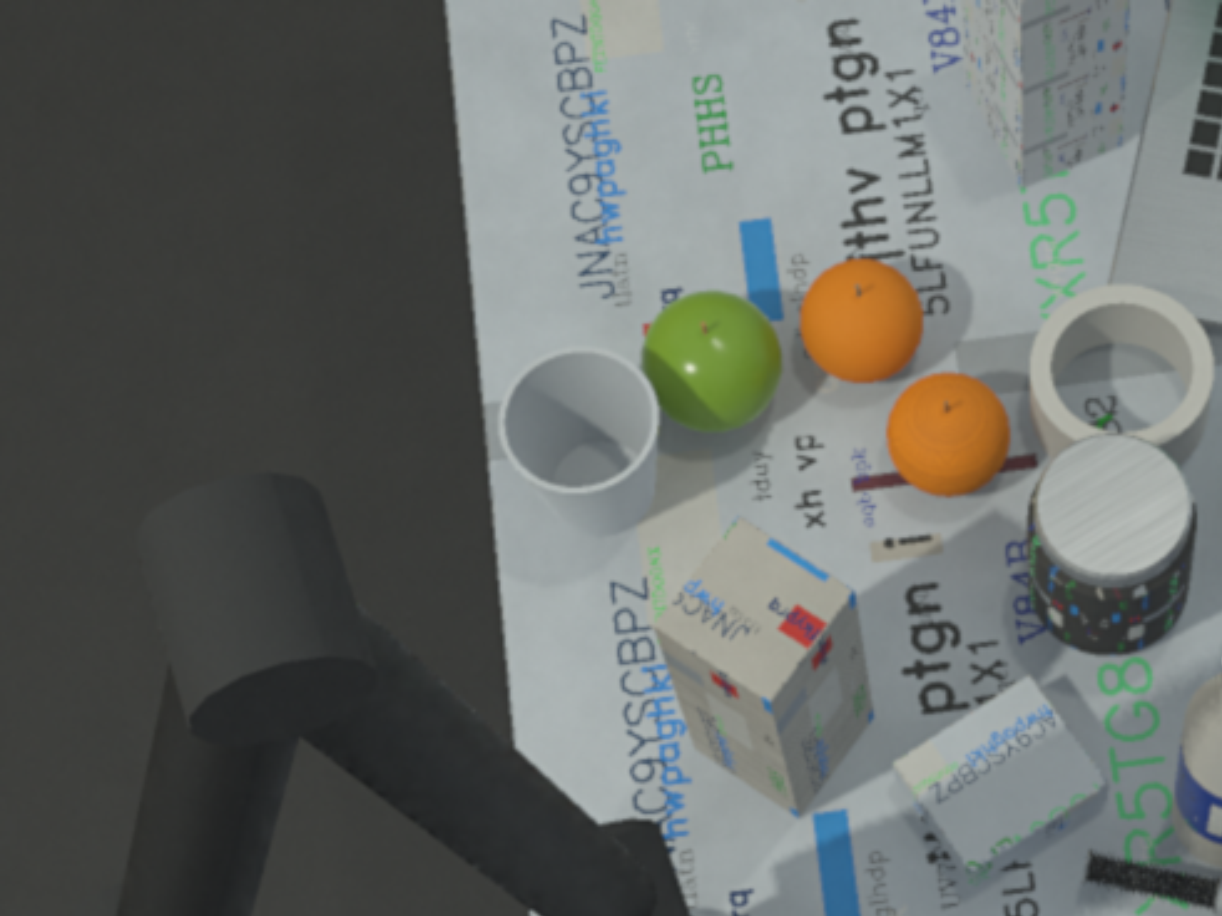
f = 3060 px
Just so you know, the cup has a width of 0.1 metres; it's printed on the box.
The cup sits 1.74 metres from the camera.
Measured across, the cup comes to 0.1 metres.
